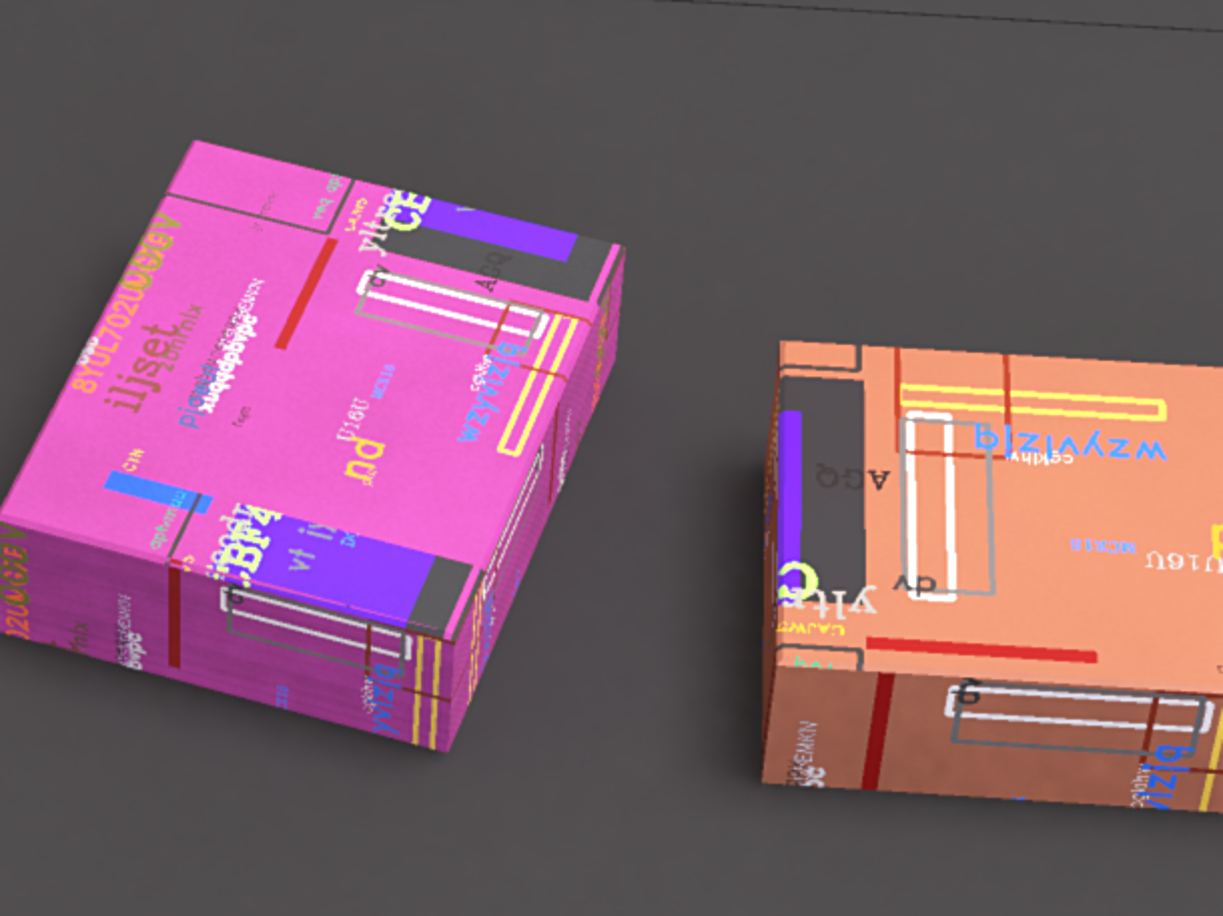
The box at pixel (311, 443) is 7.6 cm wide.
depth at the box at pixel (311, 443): 78.5 cm
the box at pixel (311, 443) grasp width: 7.6 cm
